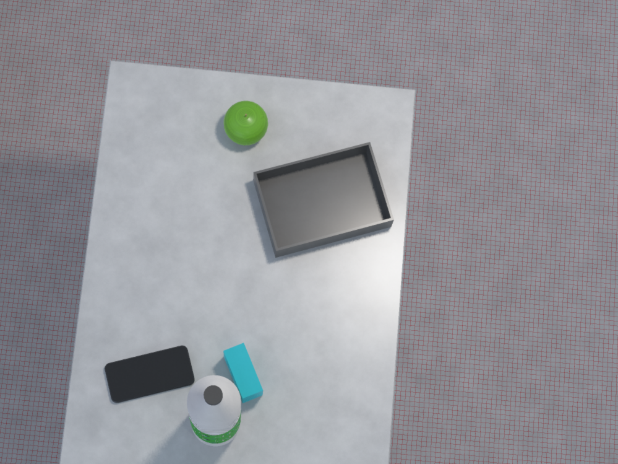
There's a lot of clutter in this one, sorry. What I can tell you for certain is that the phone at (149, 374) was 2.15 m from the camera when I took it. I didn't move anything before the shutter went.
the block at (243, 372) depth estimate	2.12 m
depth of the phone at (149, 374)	2.15 m
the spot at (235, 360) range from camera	2.12 m
